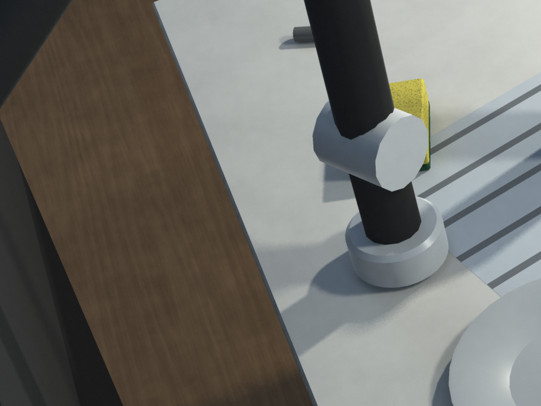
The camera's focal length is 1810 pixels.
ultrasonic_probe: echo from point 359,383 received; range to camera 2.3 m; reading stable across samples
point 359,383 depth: 2.3 m
